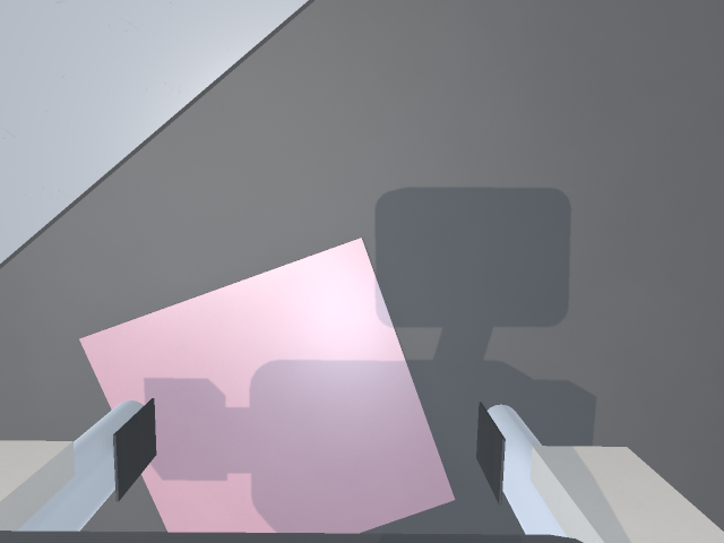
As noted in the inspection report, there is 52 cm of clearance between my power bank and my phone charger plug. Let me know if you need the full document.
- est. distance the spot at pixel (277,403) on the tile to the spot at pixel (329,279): 4.8 cm
